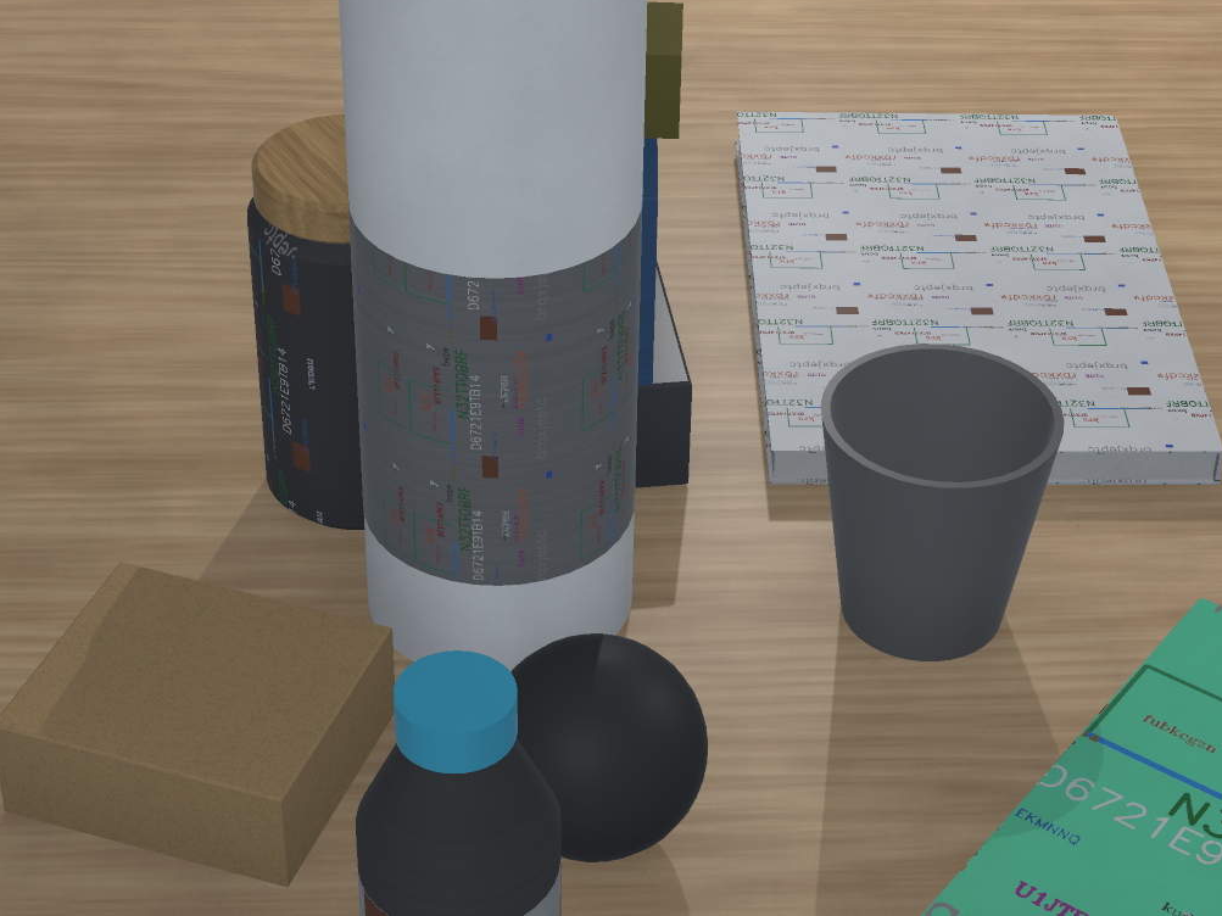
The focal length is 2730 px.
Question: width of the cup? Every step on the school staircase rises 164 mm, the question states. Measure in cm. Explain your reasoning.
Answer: Distance from the camera ≈ 86.0 cm
Endpoints: (828, 467), (1029, 533)
Span in the image = √((1029 - 828)² + (533 - 467)²) = 212 px
Real span = distance from the camera × span in the image / focal length = 86.0 × 212 / 2730 = 6.7 cm
